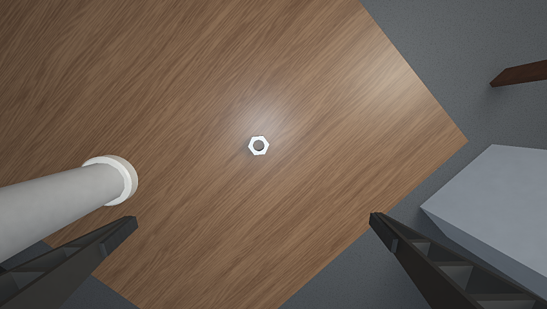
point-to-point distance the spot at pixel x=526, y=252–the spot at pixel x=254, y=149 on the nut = 131 cm.
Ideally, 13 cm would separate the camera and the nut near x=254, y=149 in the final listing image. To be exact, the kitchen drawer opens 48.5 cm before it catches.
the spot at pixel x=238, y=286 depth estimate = 39.9 cm.
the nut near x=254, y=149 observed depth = 33.5 cm.
